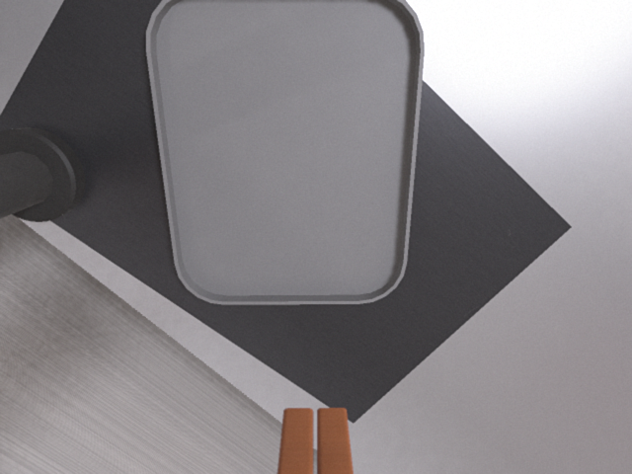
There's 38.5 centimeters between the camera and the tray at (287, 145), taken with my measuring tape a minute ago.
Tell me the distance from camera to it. 38.5 centimeters
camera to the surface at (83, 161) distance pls roughly 39.1 centimeters
